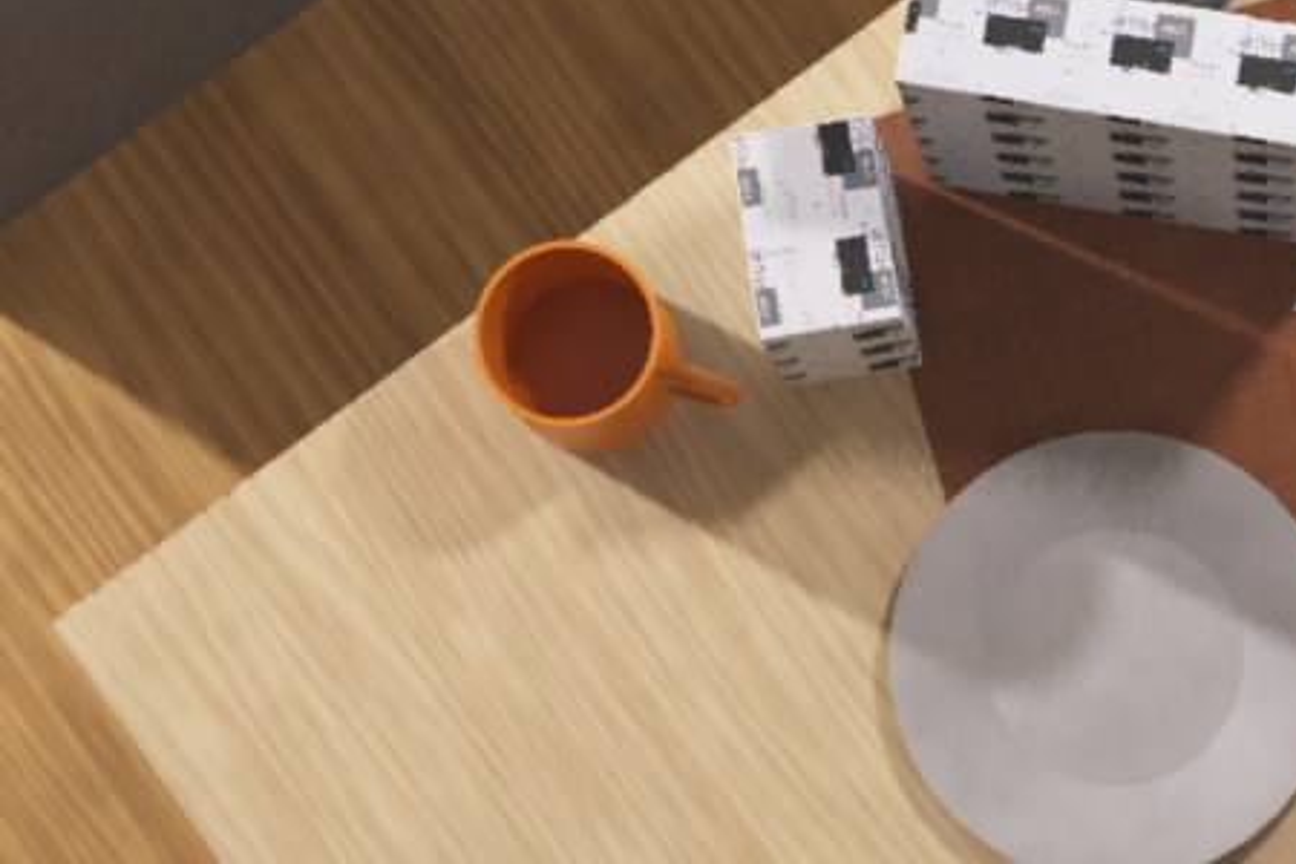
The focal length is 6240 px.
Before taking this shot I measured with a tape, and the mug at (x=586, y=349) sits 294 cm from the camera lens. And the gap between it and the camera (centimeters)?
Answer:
294 cm.
